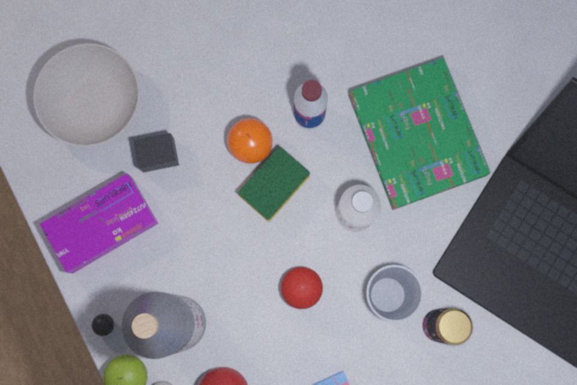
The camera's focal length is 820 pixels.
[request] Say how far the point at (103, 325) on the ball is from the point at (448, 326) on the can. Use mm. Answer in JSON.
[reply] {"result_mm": 528}
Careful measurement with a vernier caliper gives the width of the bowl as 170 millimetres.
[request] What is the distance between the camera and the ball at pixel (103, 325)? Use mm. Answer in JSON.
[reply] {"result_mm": 1281}
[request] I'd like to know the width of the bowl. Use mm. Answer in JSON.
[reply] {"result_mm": 170}
